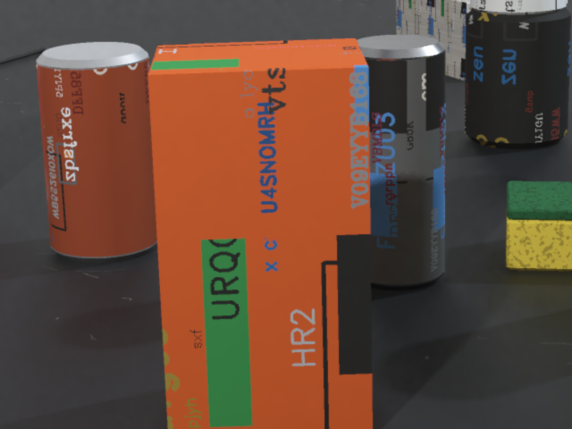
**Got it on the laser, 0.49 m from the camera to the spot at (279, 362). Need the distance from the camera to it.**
That's given as 0.49 m.

